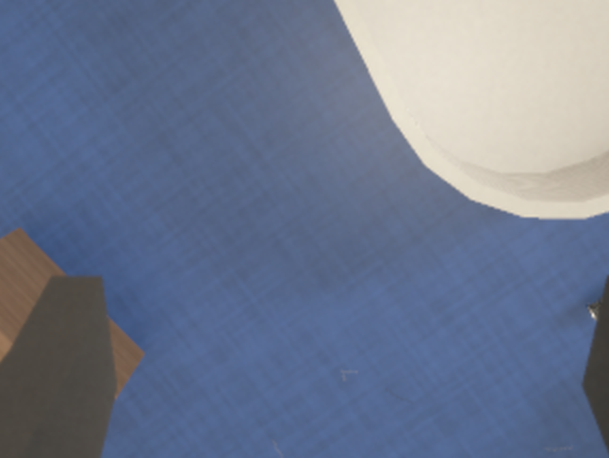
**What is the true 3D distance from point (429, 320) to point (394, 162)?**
~4.8 centimetres

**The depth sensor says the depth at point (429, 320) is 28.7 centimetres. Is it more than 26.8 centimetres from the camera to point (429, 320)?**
Yes

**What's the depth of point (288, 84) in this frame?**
~27.3 centimetres

